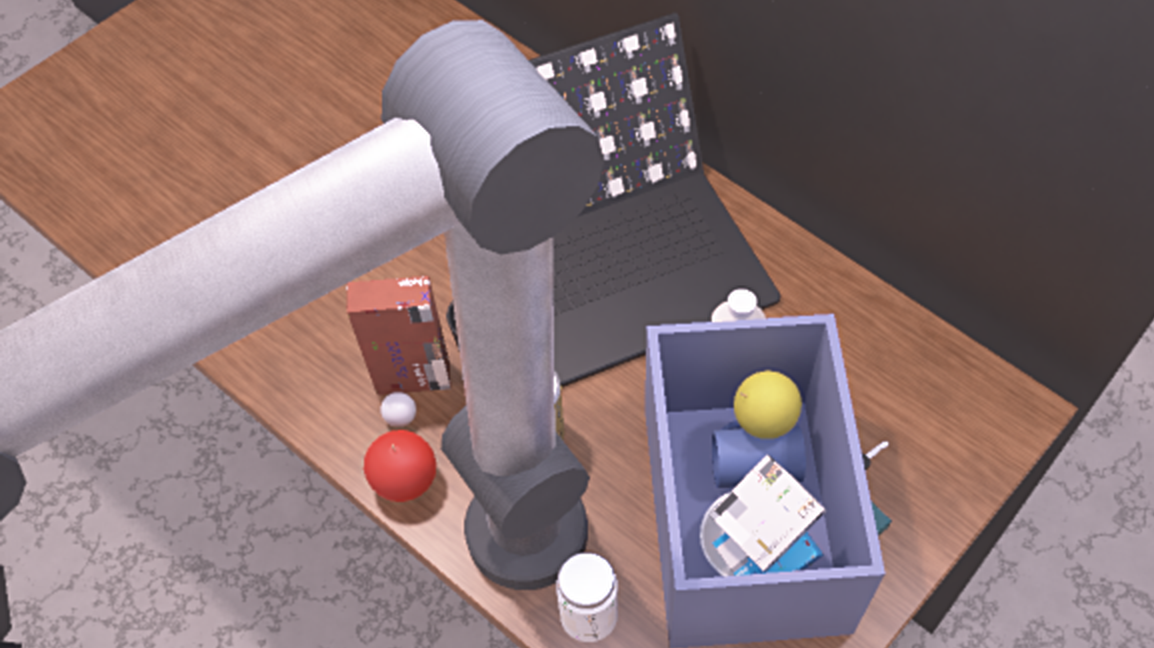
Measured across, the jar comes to 0.06 metres.
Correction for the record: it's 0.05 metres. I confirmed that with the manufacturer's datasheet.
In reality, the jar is 0.05 metres wide.
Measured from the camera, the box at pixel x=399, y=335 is 1.1 metres away.
